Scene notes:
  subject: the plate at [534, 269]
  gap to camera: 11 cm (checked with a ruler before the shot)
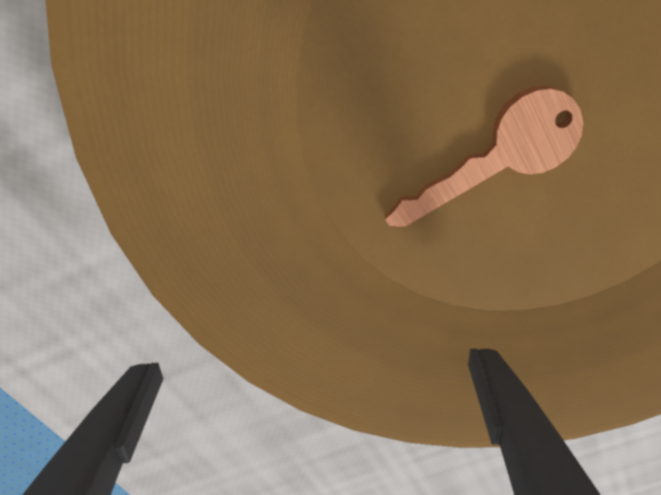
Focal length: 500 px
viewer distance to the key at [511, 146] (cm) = 9
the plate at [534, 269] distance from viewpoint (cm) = 11
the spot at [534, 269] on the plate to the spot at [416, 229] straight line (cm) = 3
